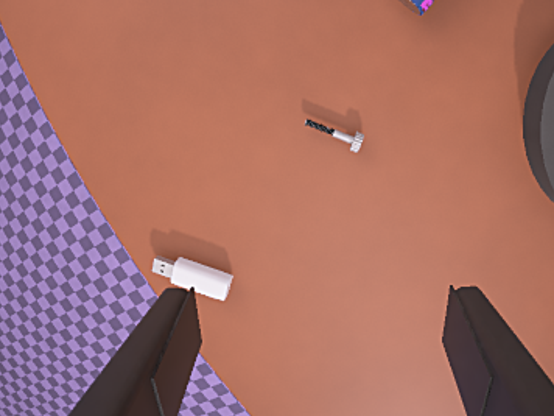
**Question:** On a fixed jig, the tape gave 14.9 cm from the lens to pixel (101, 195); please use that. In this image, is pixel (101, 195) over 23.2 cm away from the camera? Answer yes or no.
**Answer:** No.

